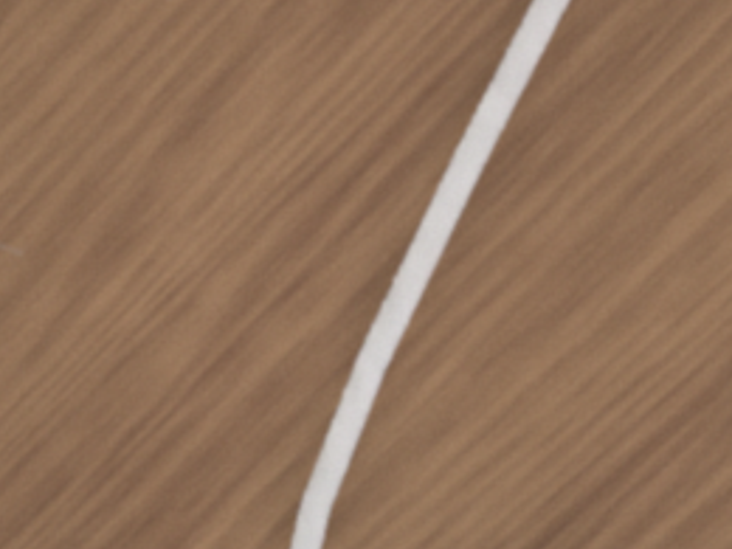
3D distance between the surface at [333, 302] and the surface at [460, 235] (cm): 2.6
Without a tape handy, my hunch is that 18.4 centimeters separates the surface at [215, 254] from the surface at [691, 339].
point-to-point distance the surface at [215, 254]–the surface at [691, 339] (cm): 8.8
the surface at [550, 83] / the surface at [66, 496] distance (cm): 11.5
